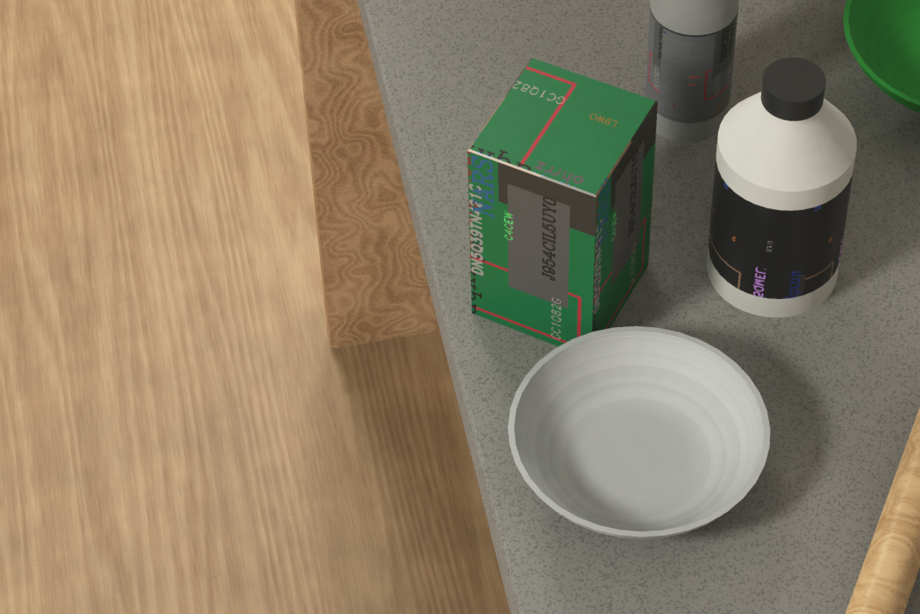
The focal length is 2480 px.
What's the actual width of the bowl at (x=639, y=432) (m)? Approx. 0.125 m
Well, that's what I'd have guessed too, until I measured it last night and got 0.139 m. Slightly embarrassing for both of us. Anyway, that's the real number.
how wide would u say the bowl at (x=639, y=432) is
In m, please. 0.139 m
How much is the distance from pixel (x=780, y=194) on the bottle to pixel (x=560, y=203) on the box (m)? Approx. 0.122 m
